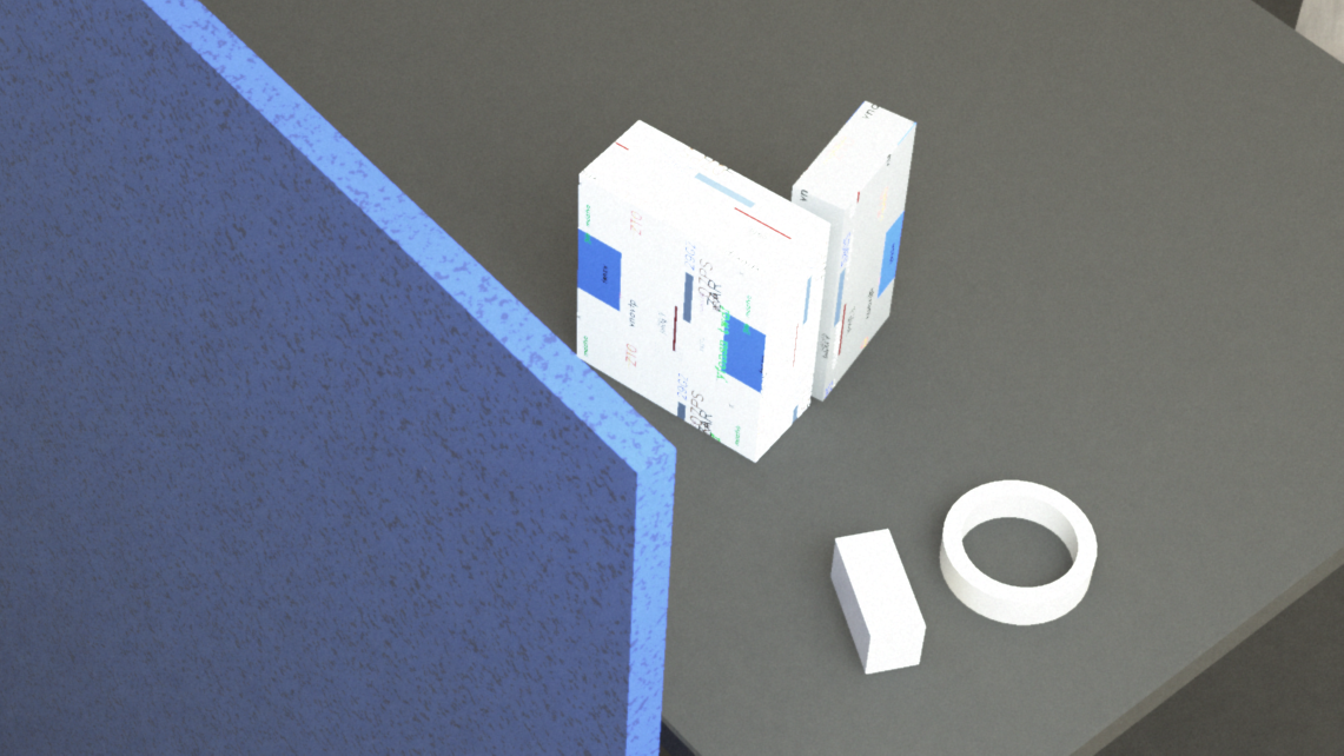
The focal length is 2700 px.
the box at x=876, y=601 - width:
0.05 m.
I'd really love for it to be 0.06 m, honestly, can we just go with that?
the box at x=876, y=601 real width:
0.05 m.
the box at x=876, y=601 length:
0.09 m.
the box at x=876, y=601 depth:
1.69 m.
